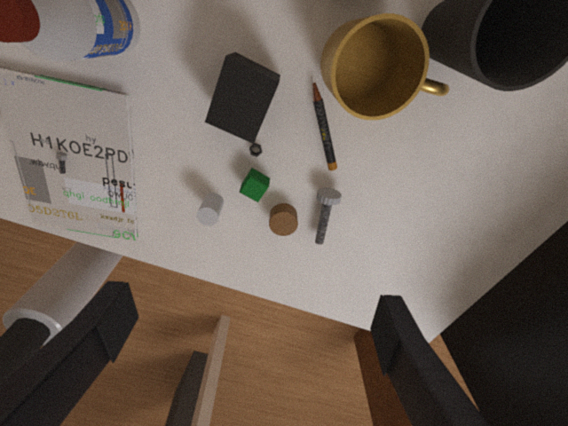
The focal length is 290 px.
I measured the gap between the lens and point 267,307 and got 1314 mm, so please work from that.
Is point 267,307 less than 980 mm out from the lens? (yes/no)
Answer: No
